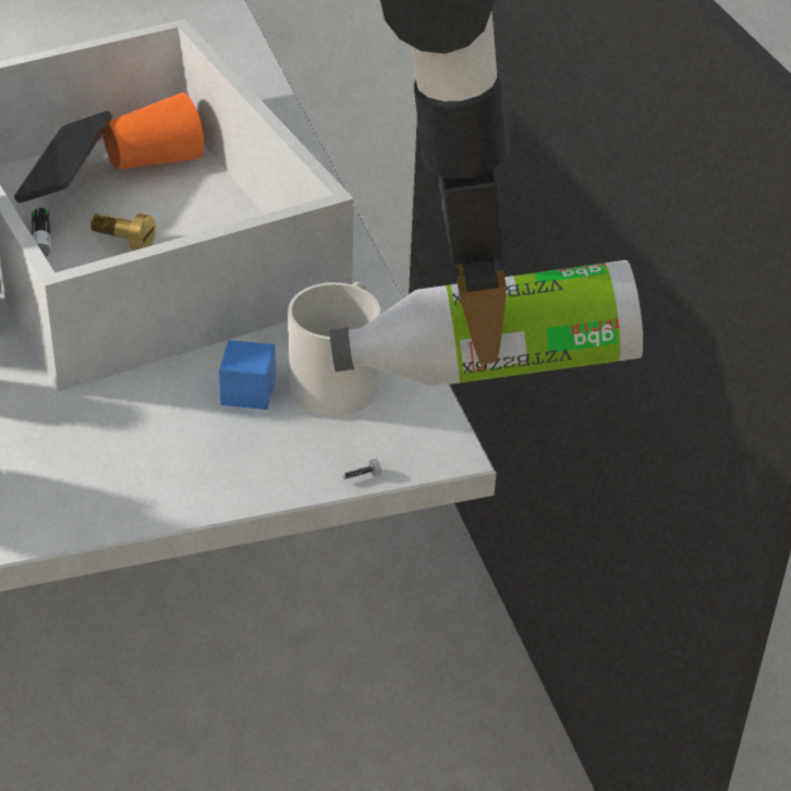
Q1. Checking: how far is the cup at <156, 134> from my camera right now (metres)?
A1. 1.68 meters

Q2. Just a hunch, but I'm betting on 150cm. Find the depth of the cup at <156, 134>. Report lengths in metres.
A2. 1.68 meters

